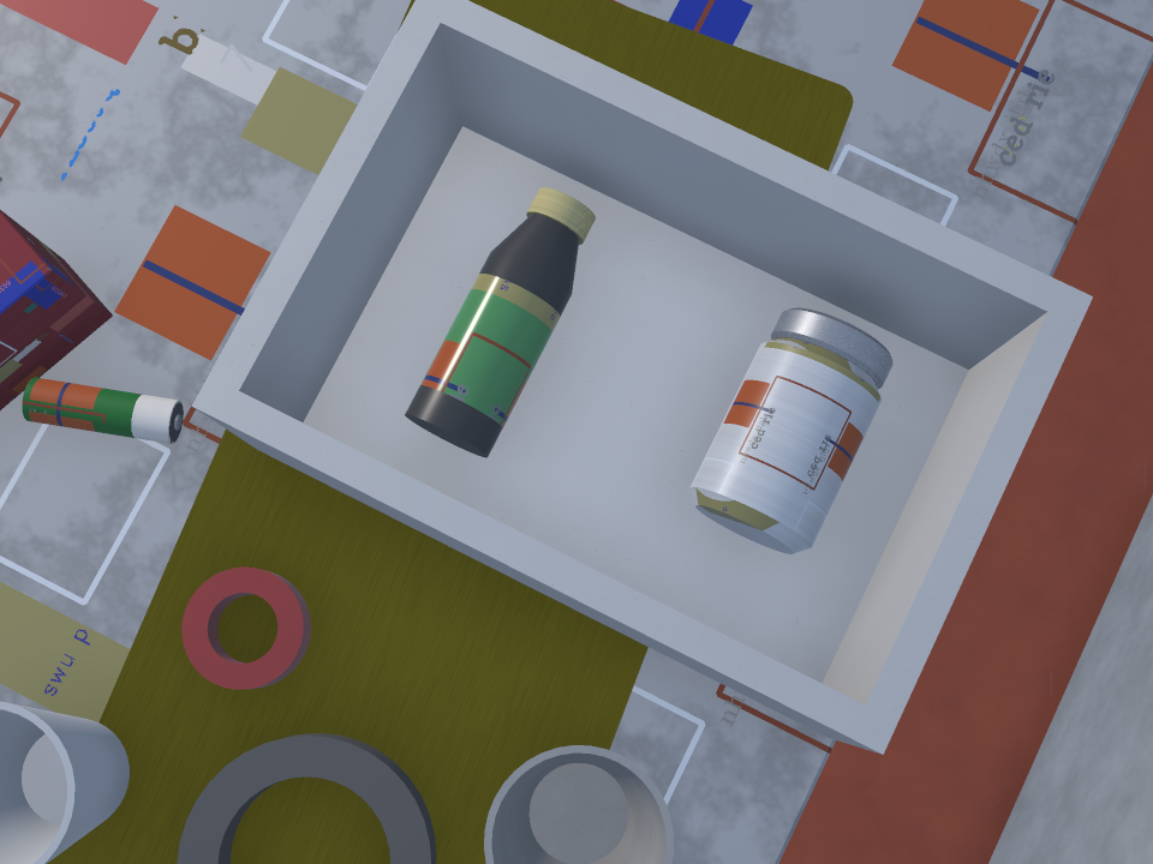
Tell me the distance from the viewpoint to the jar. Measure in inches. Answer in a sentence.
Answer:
The camera is separated from the jar by 24.6 inches.
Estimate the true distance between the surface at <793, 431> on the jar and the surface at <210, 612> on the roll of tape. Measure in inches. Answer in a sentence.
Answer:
Between the surface at <793, 431> on the jar and the surface at <210, 612> on the roll of tape, the distance is 10.8 inches.
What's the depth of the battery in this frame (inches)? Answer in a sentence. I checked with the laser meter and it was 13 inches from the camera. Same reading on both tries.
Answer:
The camera depth at the battery is 13 inches.
